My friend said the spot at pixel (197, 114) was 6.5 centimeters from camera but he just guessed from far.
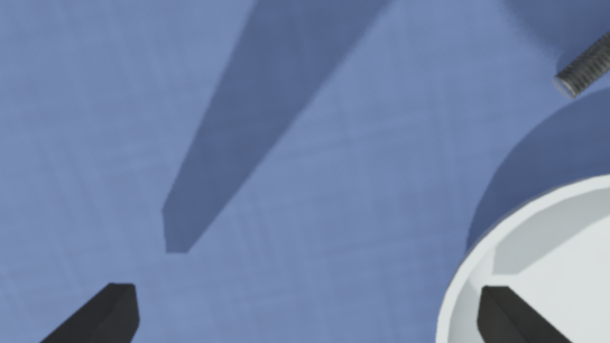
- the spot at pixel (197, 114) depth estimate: 12.4 centimeters
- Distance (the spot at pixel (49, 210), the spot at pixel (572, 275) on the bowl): 15.9 centimeters
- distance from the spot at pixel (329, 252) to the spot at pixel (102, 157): 7.3 centimeters
